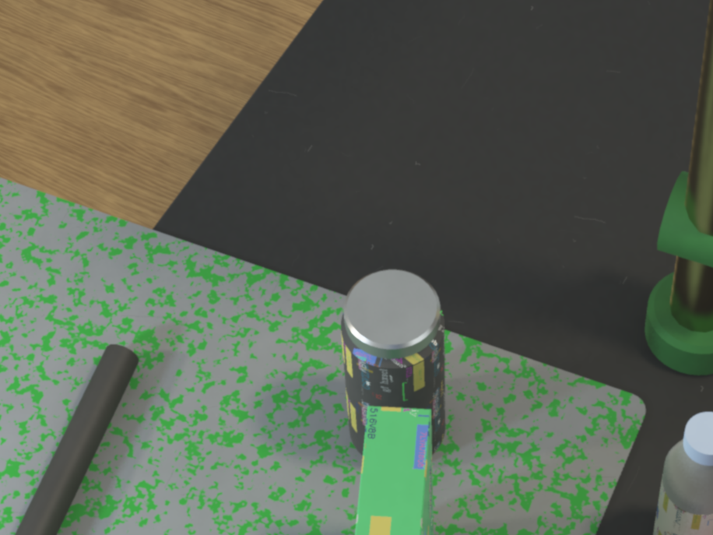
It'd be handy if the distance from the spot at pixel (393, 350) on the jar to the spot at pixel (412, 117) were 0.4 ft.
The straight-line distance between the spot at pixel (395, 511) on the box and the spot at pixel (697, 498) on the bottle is 0.6 ft.
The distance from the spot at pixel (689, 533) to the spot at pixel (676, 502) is 0.1 ft.
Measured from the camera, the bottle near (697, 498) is 4.3 ft away.
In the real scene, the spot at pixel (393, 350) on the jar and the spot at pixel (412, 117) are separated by 1.1 ft, point to point.
